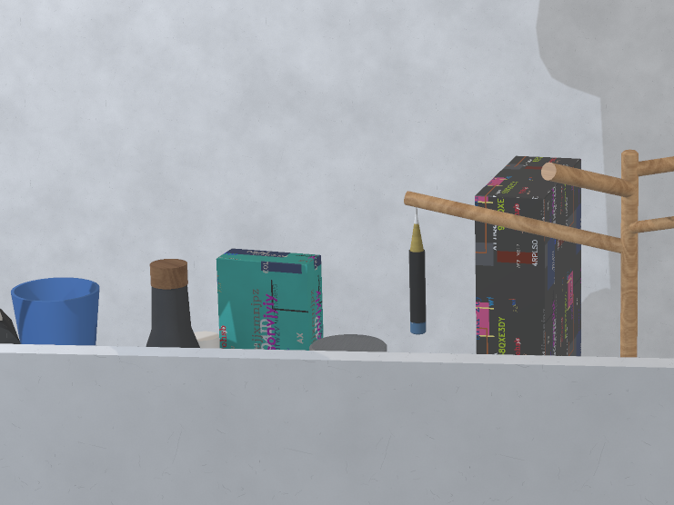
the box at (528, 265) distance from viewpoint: 227 cm
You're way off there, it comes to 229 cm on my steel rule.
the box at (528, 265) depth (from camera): 229 cm
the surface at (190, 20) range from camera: 270 cm
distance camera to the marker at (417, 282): 208 cm
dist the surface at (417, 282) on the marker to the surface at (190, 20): 71 cm
